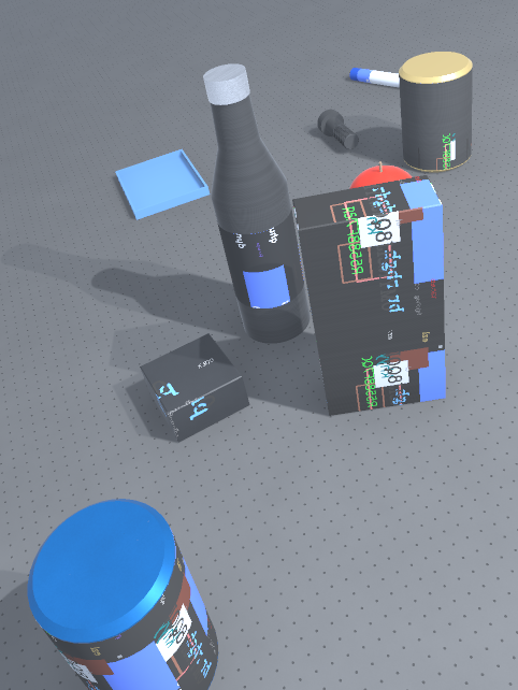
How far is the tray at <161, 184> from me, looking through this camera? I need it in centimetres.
About 83.3 cm
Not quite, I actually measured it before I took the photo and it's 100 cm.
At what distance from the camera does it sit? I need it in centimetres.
100 cm
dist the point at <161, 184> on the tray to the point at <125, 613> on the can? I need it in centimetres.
About 72.3 cm
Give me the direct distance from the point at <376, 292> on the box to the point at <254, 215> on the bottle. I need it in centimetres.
About 14 cm
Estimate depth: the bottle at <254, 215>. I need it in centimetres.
About 61 cm
